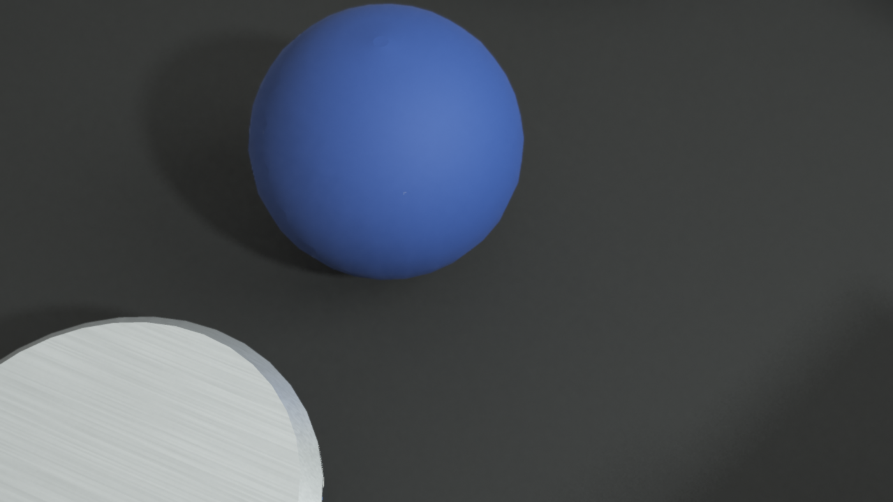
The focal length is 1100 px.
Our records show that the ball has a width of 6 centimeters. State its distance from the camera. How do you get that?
Physical size ≈ 6.0 cm (as stated)
Endpoints: (262, 80), (508, 203)
Size in the image = sqrt((508 - 262)^2 + (203 - 80)^2) = 275 px
Distance from the camera = focal length * physical size / size in the image = 1100 * 6.0 / 275 = 24.0 cm
